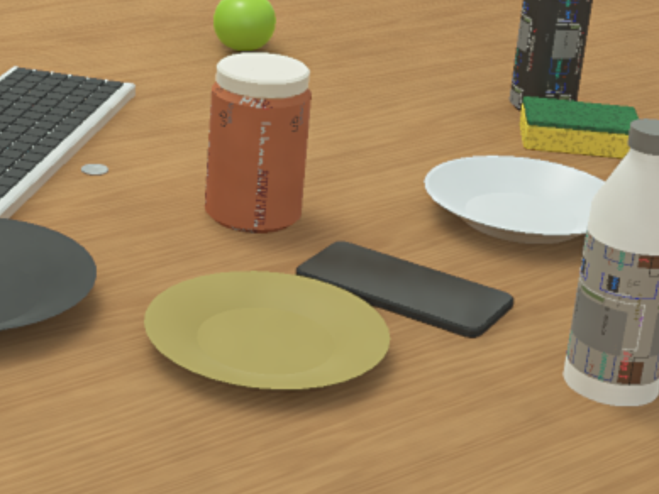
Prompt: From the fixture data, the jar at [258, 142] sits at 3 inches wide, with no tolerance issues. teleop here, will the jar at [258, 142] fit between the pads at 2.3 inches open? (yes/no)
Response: No

